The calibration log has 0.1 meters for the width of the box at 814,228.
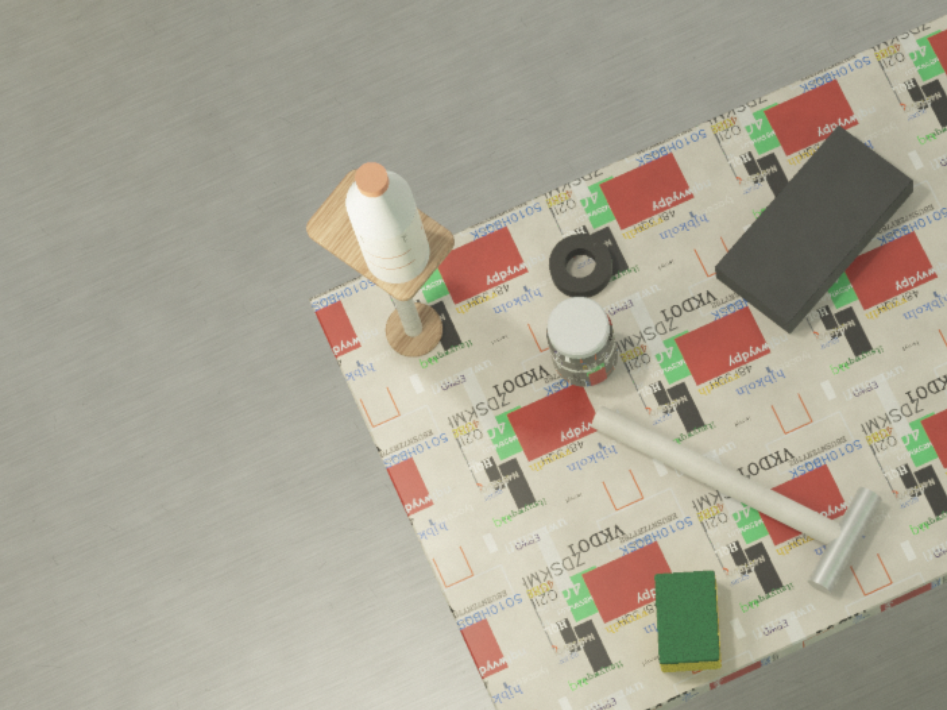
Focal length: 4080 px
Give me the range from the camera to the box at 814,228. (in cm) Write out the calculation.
Real size = 10.0 cm (as stated)
Edges: (776, 195), (851, 261)
Size in pixels = sqrt((851 - 776)^2 + (261 - 195)^2) = 100 px
Depth = focal length * real size / size in pixels = 4080 * 10.0 / 100 = 408.0 cm
